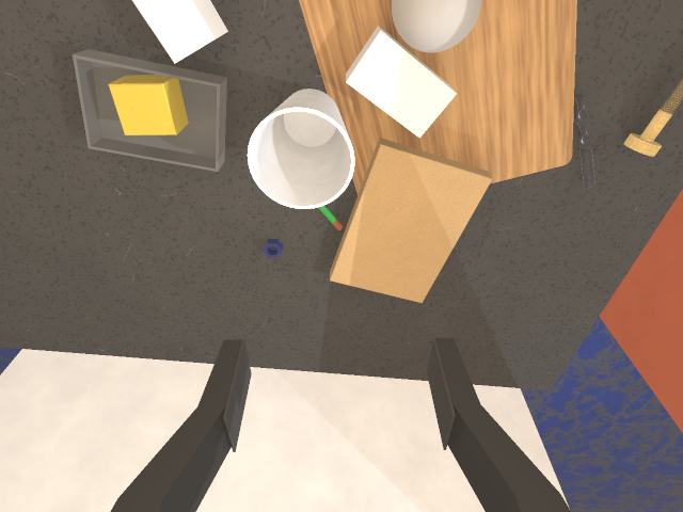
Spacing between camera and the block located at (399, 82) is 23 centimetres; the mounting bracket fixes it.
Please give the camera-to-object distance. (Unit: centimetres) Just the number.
23
